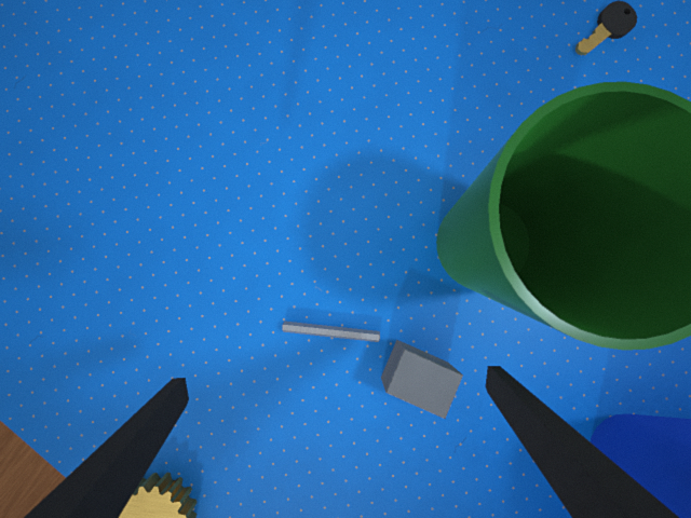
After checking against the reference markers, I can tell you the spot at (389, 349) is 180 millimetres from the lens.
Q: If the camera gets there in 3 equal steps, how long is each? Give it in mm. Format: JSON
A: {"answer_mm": 60}
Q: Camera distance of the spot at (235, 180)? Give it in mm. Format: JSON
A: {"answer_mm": 185}
